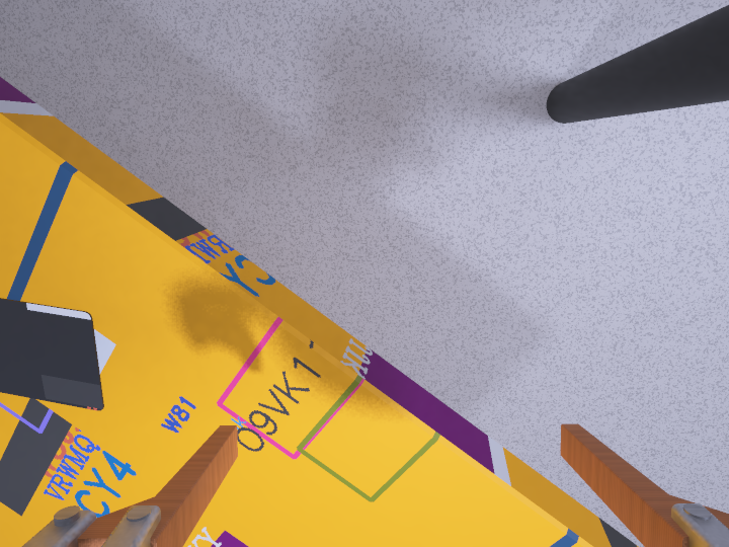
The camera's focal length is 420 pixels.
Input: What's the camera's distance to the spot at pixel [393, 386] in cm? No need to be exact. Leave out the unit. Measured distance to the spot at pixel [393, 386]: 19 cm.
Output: 19
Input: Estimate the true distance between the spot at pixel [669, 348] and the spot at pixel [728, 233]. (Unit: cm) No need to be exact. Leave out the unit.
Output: 31
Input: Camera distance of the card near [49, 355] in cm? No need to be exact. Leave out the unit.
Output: 20
